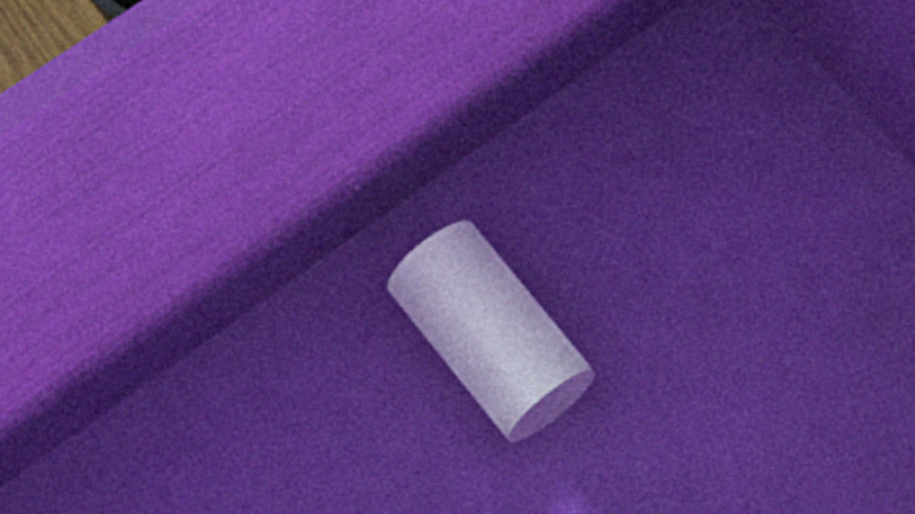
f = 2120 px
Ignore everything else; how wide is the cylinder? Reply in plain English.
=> The width of the cylinder is 2.8 cm.
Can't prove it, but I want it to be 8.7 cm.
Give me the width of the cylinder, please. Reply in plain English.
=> The width of the cylinder is 2.8 cm.
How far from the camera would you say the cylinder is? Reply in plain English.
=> In camera coordinates, the cylinder has a depth of 56.4 cm.
